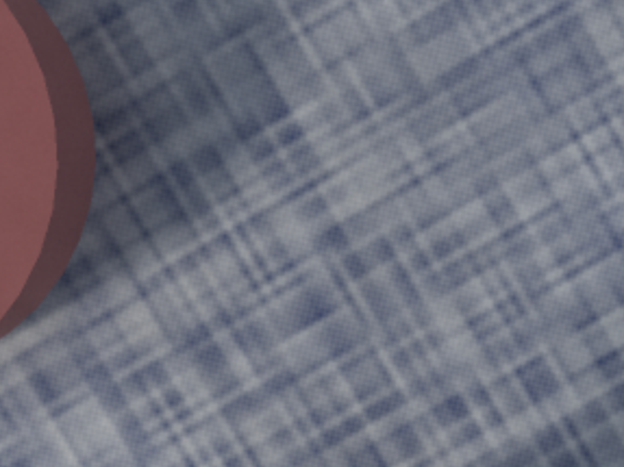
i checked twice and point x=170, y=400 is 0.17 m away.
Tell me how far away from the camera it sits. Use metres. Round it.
0.17 m
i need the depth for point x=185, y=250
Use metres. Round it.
0.17 m
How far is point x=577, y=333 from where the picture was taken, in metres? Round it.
0.17 m
